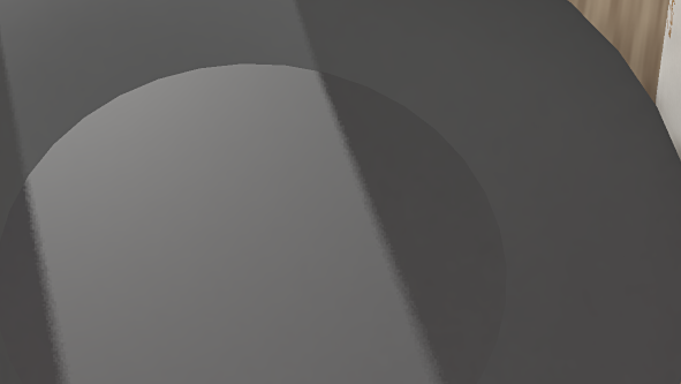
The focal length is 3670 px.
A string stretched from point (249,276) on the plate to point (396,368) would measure 5 cm.
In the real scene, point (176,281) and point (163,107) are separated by 6 cm, point to point.
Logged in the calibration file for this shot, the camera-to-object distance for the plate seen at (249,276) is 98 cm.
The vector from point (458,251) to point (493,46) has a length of 6 cm.
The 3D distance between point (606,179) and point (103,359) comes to 14 cm.
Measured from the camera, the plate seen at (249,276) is 98 cm away.
